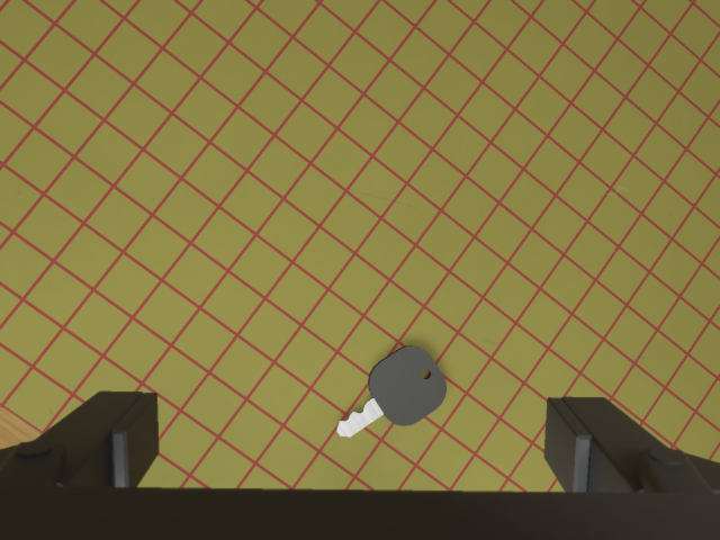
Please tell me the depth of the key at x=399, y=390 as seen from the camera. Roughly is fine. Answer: 11 inches
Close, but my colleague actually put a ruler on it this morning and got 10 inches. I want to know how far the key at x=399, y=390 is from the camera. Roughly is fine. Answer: 10 inches
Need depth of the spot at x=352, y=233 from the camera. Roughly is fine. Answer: 10 inches
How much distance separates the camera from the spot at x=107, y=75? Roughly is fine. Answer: 10 inches
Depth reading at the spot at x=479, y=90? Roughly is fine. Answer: 10 inches
